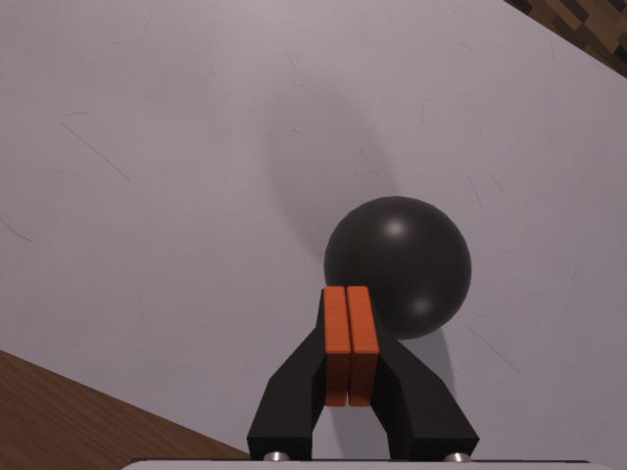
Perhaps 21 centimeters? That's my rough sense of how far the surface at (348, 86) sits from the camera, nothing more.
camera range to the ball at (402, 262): 13 centimeters
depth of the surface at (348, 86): 19.7 centimeters
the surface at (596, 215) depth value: 21.7 centimeters
